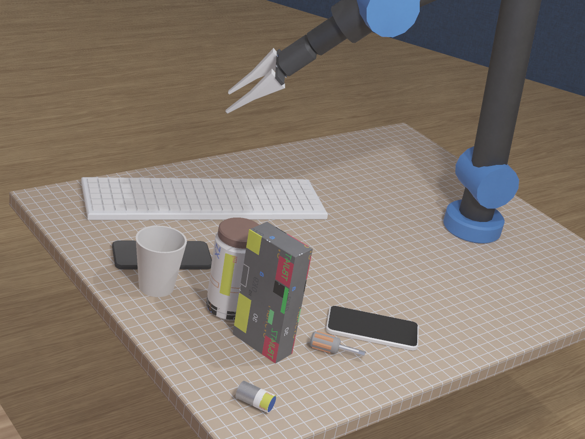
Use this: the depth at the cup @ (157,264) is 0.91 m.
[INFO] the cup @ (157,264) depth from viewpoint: 0.91 m
